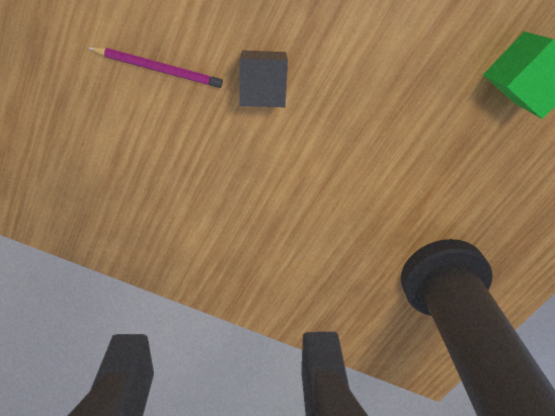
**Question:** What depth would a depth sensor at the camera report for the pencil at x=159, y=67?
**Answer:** 35.6 centimeters

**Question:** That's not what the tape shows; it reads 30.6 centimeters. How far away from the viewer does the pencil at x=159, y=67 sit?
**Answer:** 30.6 centimeters

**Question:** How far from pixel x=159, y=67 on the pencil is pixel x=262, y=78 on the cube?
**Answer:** 7.7 centimeters

